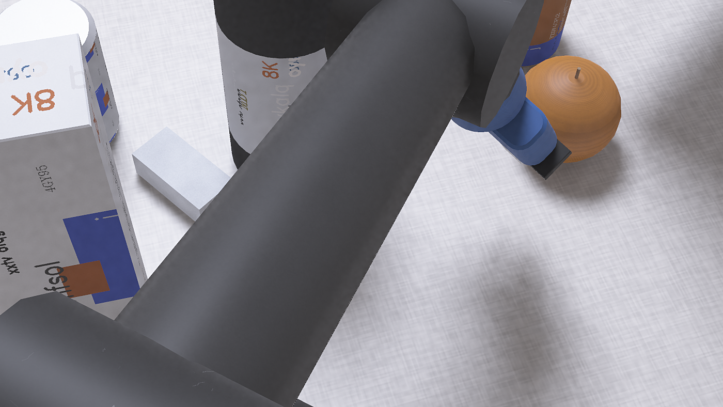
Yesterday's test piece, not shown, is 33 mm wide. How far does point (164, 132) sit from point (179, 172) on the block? 38 mm
